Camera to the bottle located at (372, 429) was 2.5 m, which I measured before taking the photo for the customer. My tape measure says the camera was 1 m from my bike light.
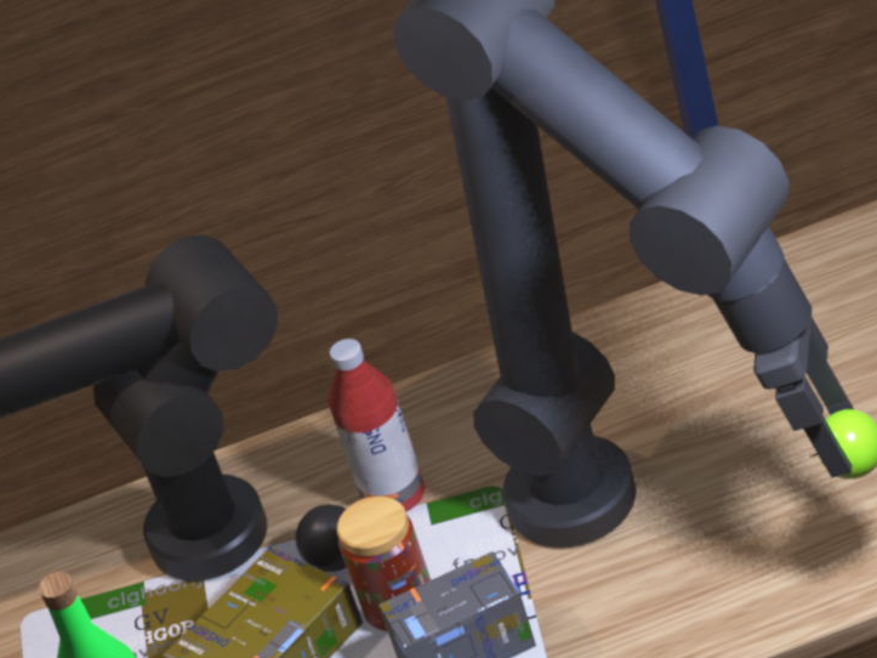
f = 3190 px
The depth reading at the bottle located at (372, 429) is 2.5 m.
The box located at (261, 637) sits 2.44 m from the camera.
